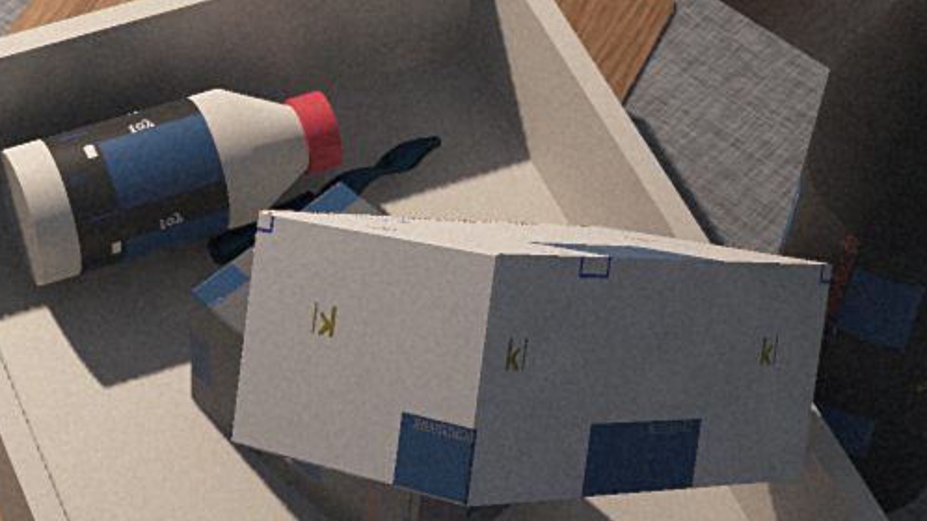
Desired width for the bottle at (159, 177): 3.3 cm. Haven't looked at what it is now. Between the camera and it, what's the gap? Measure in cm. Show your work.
True size ≈ 5.1 cm
Edge pixels: (154, 107), (193, 238)
Apparent size = sqrt((193 - 154)^2 + (238 - 107)^2) = 137 px
Focal length ≈ 2540 px
Depth = focal length * true size / apparent size = 2540 * 5.1 / 137 = 94.6 cm
